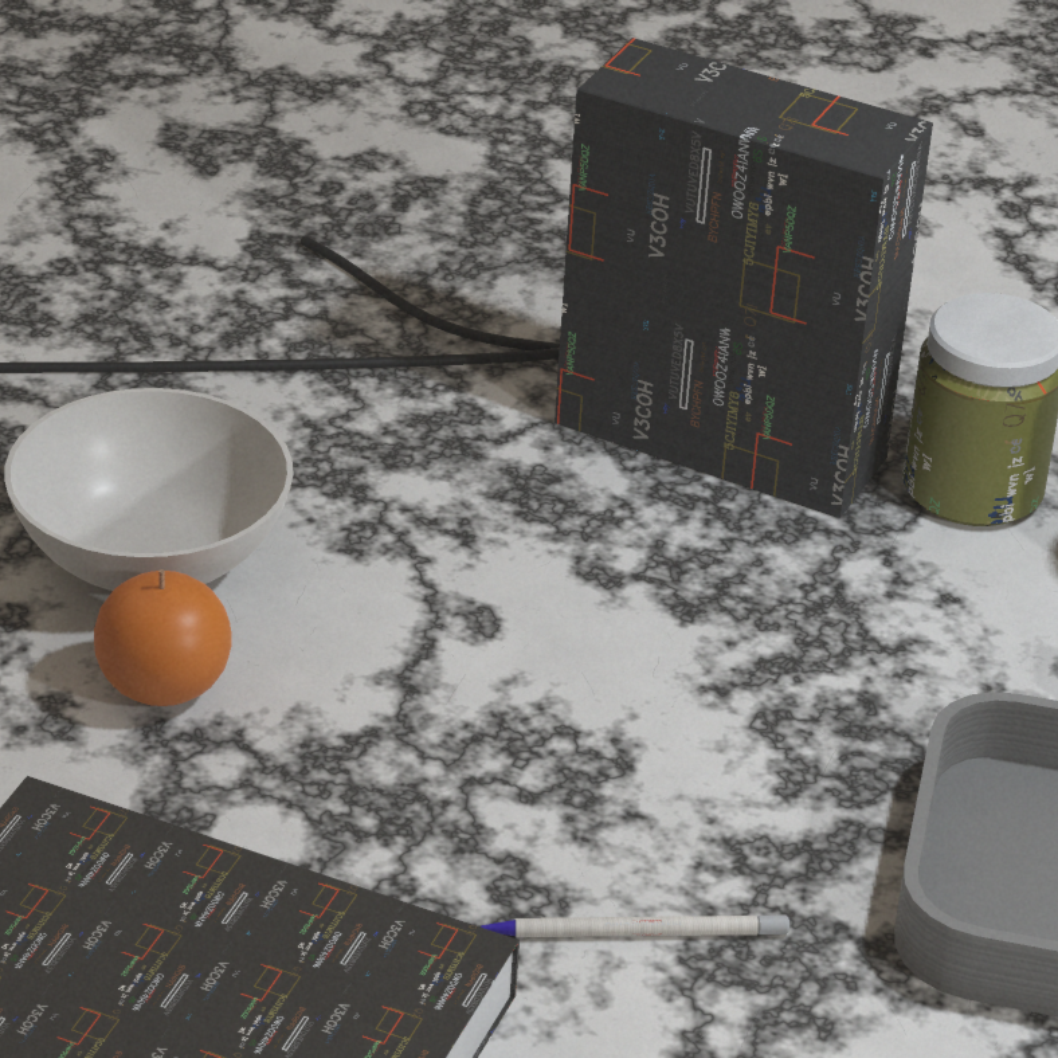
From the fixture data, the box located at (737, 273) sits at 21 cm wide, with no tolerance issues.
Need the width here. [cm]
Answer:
21 centimetres
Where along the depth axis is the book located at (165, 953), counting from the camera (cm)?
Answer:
176 centimetres
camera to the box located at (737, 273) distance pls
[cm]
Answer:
208 centimetres
